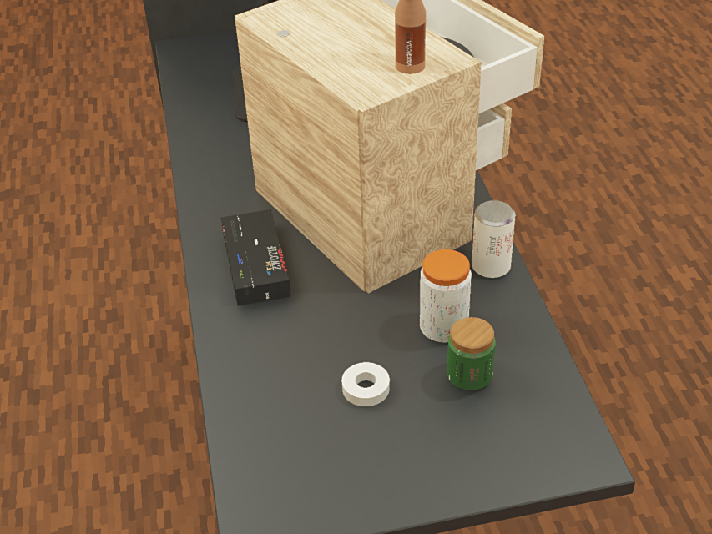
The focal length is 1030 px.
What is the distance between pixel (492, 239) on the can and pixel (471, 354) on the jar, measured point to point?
0.25 m

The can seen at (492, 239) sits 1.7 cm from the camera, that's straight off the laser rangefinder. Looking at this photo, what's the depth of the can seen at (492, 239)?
Roughly 1.69 m. The 1.7 cm figure must have the wrong number or unit.

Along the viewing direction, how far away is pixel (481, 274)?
1.75 m

